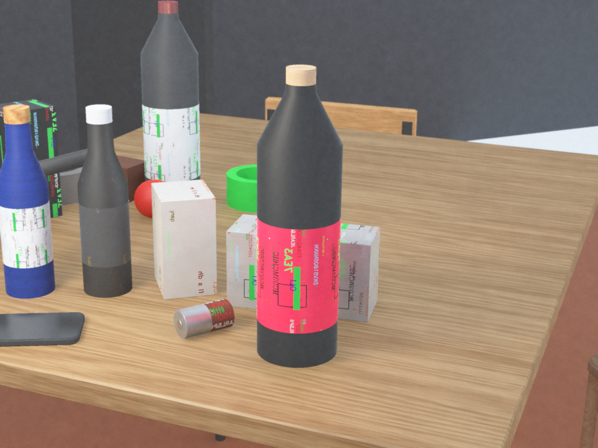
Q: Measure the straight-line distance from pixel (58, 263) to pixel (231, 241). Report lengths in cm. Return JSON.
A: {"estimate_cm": 28.9}
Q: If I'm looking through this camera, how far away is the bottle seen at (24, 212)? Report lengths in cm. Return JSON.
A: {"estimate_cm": 117.6}
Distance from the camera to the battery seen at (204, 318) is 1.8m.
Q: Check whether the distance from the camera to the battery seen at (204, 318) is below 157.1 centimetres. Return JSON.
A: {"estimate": false}
